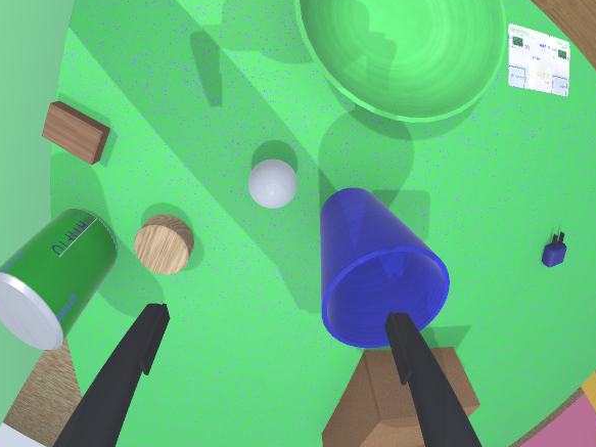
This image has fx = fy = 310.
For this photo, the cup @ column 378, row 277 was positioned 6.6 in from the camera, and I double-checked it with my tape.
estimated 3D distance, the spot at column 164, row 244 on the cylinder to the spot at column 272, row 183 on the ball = 3.1 in
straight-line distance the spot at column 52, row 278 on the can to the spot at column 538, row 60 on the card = 12.7 in
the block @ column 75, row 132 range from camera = 5.6 in
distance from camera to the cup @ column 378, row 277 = 6.6 in
